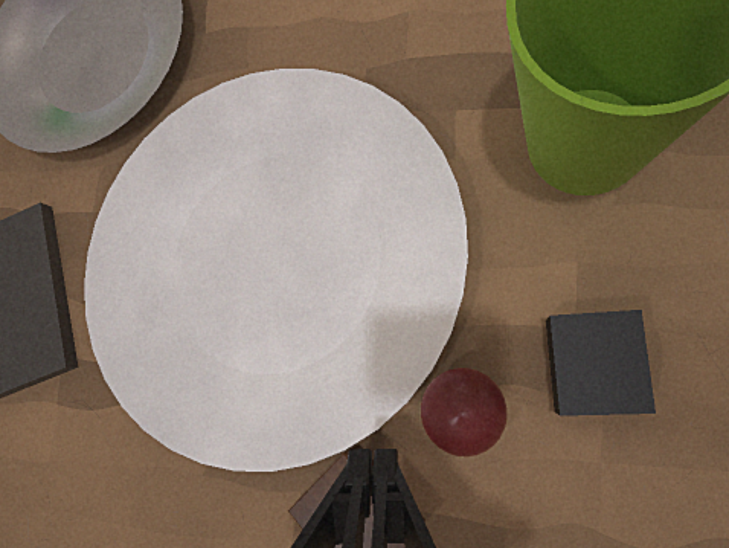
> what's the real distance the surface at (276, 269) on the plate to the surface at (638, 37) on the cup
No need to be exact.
About 8 inches.
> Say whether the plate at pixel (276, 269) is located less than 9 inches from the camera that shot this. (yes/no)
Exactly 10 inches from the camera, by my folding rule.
No.
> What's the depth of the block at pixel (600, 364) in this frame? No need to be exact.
About 7 inches.
